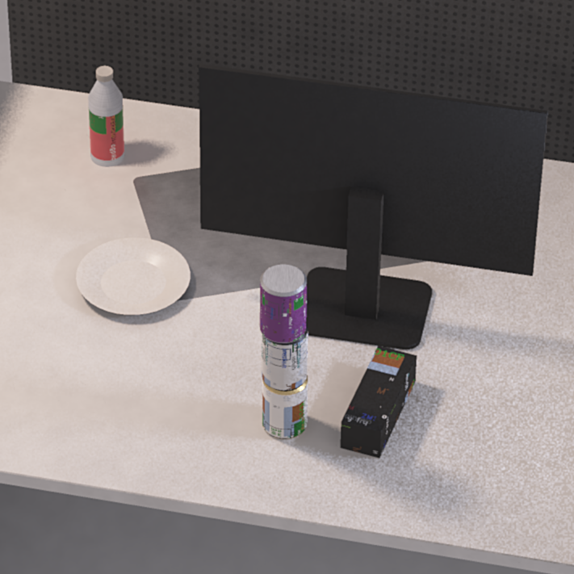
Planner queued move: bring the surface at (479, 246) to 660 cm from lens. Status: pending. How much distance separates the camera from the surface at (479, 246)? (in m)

5

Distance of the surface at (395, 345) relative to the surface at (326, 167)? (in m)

0.35

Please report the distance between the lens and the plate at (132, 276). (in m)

5.2

